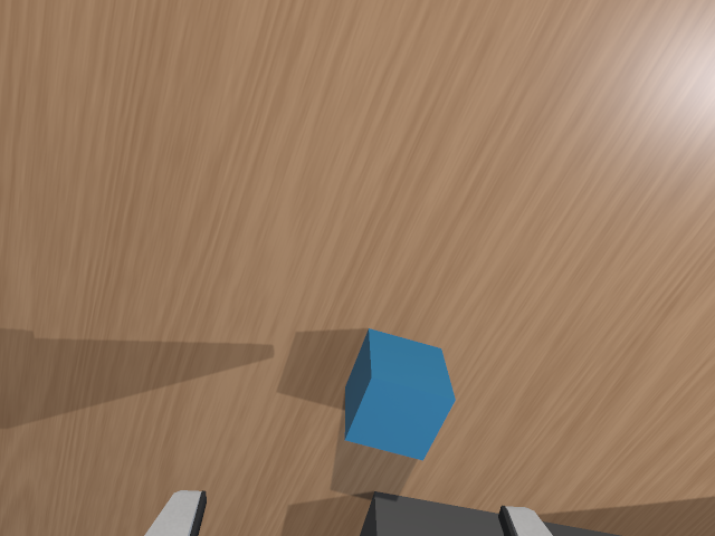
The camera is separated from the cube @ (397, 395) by 16.5 cm.
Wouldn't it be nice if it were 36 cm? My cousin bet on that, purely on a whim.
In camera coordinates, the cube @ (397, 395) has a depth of 16.5 cm.
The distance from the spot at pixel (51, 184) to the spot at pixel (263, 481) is 14.9 cm.
